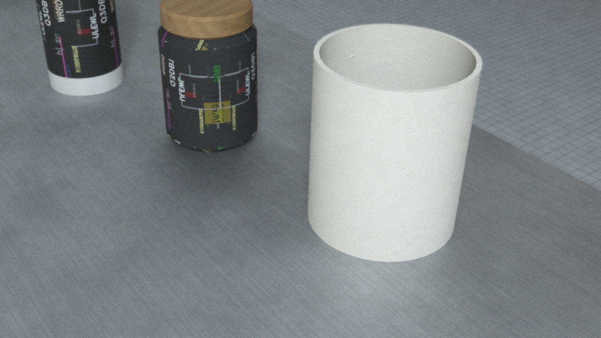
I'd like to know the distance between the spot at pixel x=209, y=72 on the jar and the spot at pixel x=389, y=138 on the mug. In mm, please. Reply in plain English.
Just about 151 millimetres.
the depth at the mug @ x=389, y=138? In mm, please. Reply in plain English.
368 millimetres.
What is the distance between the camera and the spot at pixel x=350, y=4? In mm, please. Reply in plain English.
Roughly 2605 millimetres from the viewpoint.
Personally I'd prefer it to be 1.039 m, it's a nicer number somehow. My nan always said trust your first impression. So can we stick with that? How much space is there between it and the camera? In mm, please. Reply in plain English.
The spot at pixel x=350, y=4 sits about 2605 millimetres away.
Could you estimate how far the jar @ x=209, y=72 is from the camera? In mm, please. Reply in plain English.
It's 467 millimetres away.
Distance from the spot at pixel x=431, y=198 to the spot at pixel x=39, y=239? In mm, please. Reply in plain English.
Close to 226 millimetres.
